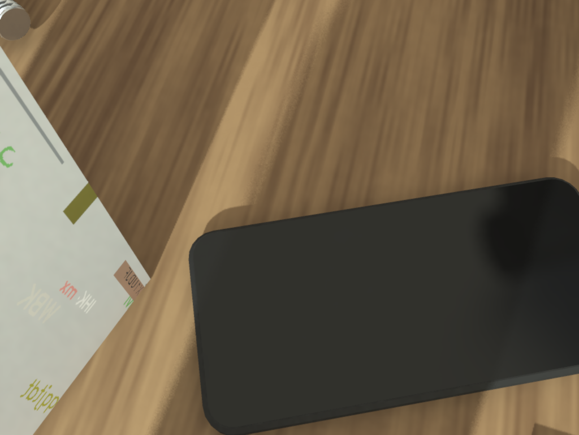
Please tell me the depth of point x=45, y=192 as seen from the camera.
About 137 mm.

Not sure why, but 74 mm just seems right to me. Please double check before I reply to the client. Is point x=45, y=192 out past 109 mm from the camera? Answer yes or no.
Yes

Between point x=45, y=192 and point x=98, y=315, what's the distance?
Looks like 66 mm.

